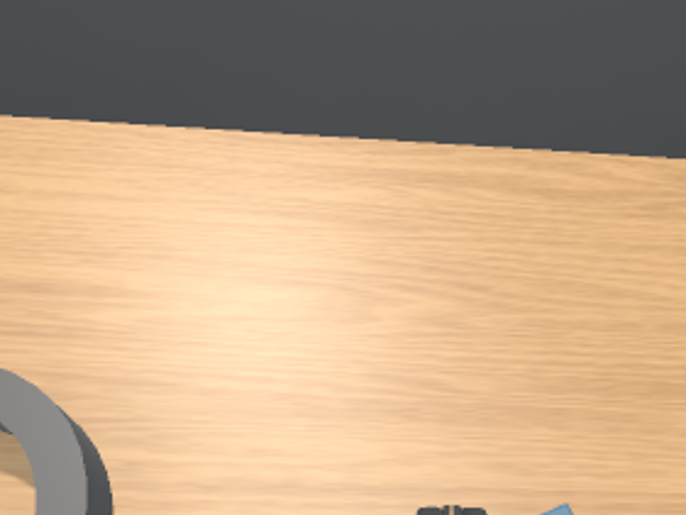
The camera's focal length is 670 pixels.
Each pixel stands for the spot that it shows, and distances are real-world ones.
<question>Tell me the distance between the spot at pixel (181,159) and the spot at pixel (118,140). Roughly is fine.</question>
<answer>Approximately 1in.</answer>
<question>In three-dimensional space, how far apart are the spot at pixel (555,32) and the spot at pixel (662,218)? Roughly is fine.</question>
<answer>Approximately 15in.</answer>
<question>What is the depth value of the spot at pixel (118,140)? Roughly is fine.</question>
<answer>Approximately 12in.</answer>
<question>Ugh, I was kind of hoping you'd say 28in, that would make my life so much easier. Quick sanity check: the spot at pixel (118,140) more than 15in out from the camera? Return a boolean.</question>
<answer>False</answer>
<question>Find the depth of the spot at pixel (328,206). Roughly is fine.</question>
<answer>Approximately 11in.</answer>
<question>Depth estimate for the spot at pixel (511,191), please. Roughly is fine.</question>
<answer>Approximately 11in.</answer>
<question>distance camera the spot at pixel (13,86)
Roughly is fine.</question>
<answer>Approximately 28in.</answer>
